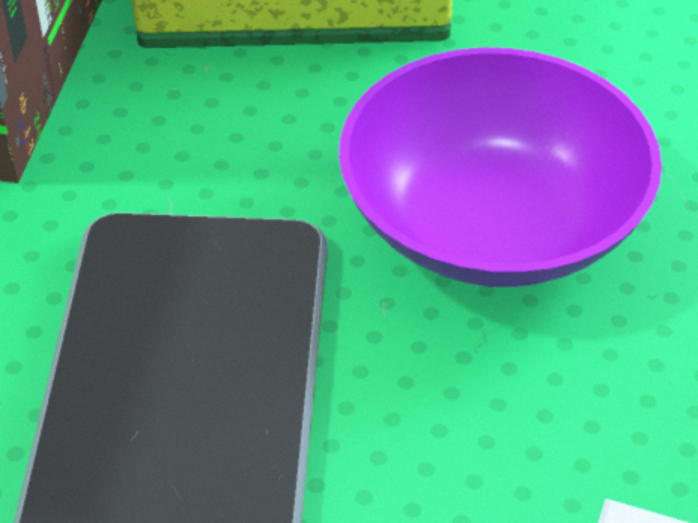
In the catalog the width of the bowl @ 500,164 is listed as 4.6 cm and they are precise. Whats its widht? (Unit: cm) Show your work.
True size = 4.6 cm (as stated)
No estimate is needed, so the answer is 4.6 cm.
